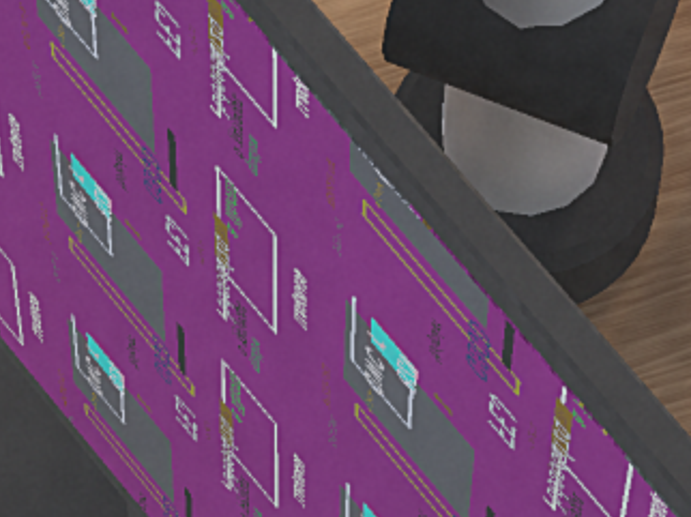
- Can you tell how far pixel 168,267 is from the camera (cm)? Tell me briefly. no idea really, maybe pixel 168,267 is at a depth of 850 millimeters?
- About 106.2 centimeters.
